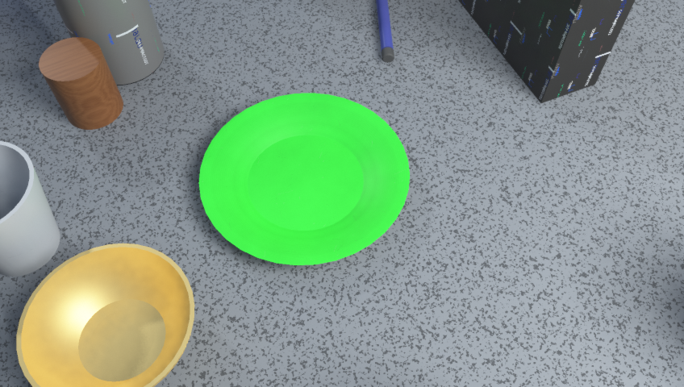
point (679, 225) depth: 50.1 cm.
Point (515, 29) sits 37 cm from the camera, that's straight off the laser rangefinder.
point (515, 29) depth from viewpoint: 37 cm.
